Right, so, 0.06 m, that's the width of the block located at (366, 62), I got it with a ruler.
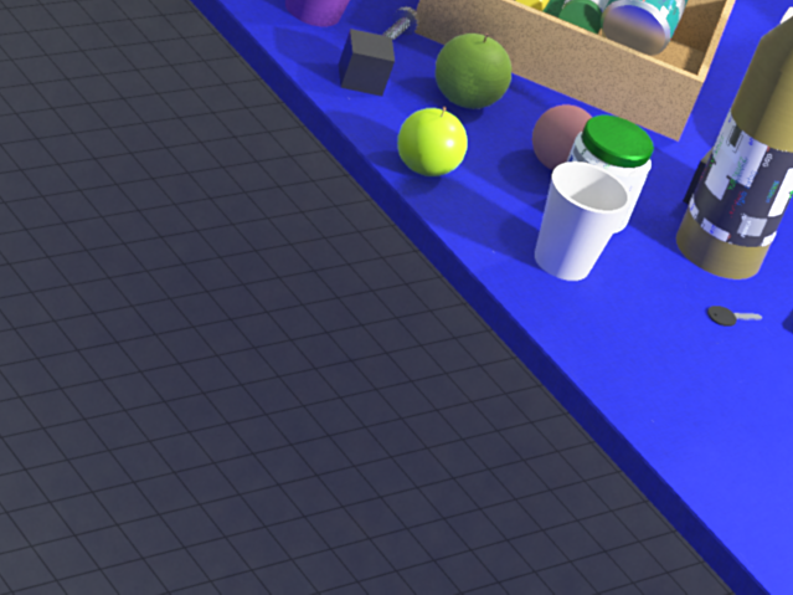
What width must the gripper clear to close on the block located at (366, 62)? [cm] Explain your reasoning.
Physical size ≈ 6.0 cm, as given
There's nothing to calculate: the width is 6.0 cm.
